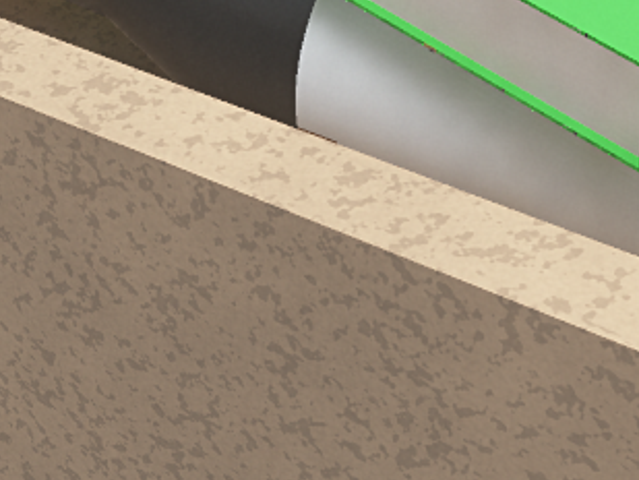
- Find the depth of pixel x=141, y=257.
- Approximately 22.3 centimeters
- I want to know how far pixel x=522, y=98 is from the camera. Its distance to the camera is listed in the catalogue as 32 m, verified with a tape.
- I think there's been a mix-up: it looks like 31.8 centimeters, not 32 m.
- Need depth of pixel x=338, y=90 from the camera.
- Approximately 35.5 centimeters
